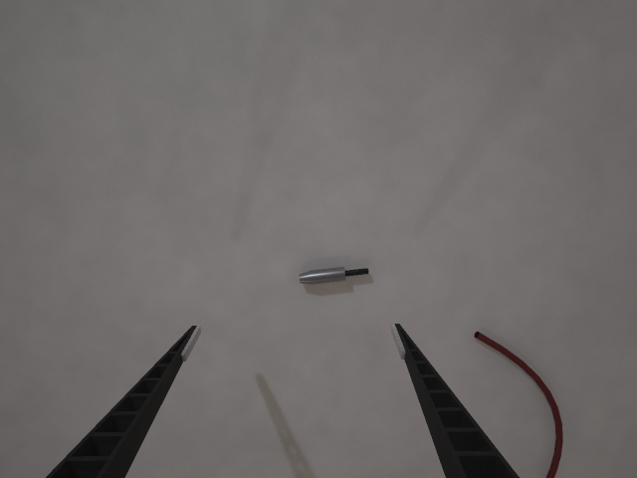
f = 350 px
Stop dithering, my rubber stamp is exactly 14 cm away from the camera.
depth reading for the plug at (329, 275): 20 cm.
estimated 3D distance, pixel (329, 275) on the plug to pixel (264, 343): 6 cm.
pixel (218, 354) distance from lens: 22 cm.
